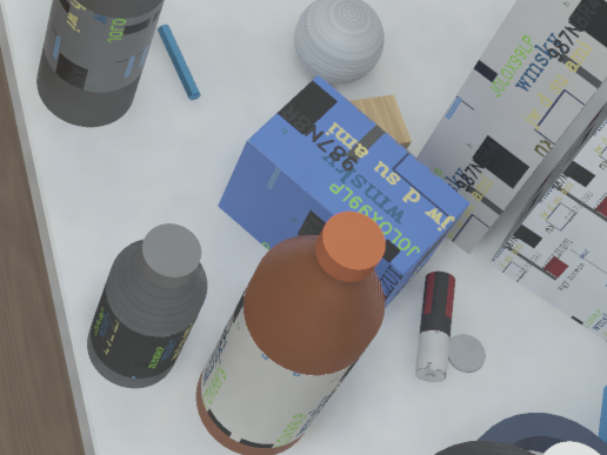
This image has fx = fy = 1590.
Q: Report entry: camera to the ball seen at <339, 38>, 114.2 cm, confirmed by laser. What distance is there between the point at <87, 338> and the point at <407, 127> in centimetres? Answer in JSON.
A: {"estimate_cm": 30.5}
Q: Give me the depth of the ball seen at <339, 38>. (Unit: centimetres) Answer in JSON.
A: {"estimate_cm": 114.2}
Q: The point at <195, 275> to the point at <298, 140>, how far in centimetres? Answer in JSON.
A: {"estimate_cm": 14.3}
